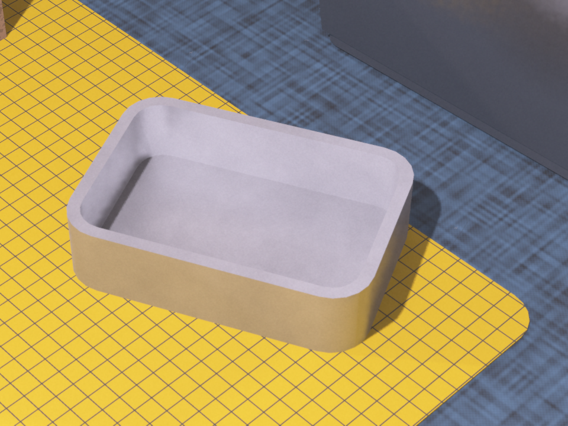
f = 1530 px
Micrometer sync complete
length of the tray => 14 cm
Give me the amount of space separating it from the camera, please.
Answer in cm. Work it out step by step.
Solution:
True size = 14.0 cm (your figure)
Edge pixels: (84, 176), (396, 262)
Size in pixels = √((396 − 84)² + (262 − 176)²) = 324 px
Depth = focal length × true size / size in pixels = 1530 × 14.0 / 324 = 66.1 cm
